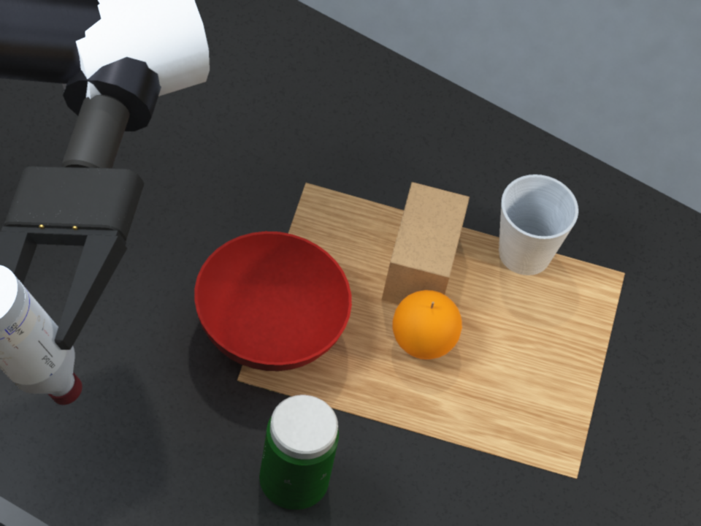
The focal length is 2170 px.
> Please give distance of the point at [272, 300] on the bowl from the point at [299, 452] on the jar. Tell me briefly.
About 0.27m.
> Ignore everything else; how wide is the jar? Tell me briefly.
Just about 0.07m.
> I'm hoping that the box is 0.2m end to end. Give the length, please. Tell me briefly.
It measures roughly 0.12m.
